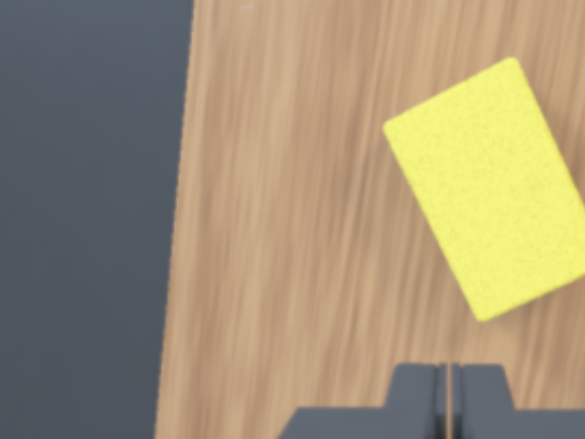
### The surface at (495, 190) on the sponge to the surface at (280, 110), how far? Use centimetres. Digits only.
12.8

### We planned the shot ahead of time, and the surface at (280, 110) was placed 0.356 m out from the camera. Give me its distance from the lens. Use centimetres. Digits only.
35.6

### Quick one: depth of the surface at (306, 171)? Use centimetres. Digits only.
35.4

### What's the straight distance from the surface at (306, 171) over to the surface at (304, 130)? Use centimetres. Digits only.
2.2

